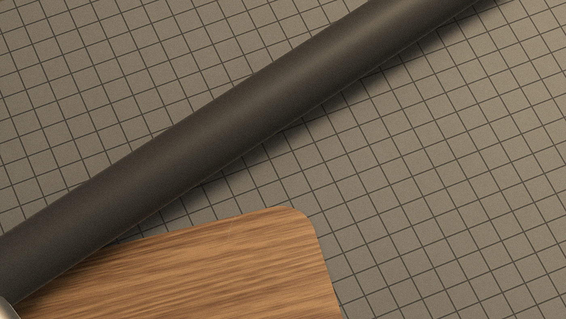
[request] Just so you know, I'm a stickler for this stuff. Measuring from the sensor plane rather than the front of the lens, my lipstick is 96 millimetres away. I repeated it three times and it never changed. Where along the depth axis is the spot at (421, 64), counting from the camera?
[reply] Approximately 682 millimetres.
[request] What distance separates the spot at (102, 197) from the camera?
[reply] Its depth is about 620 millimetres.
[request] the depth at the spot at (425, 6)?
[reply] 667 millimetres.
